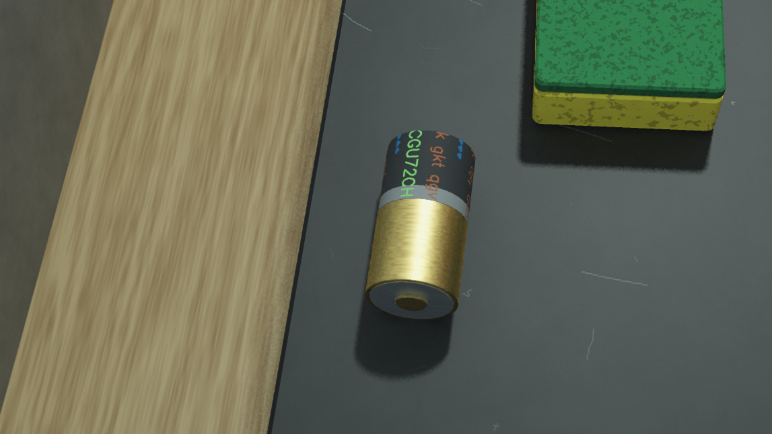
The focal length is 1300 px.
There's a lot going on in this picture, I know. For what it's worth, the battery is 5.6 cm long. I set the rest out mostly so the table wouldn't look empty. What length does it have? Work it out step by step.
Actual span = 5.6 cm (as stated)
There's nothing to calculate: the length is 5.6 cm.
